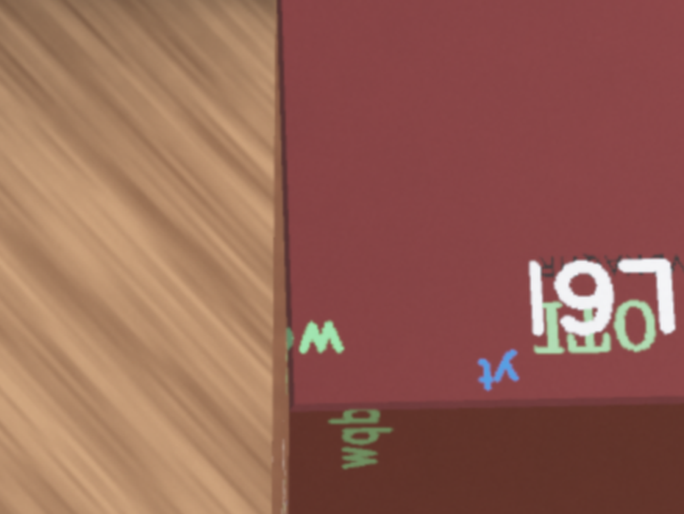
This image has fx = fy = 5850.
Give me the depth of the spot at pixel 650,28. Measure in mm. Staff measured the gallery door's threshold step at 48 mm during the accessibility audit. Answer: 857 mm or so.
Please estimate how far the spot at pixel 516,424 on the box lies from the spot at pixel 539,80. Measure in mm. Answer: Looks like 54 mm.
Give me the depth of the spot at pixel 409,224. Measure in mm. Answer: I'd say 839 mm.
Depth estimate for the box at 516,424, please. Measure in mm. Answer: Roughly 830 mm.
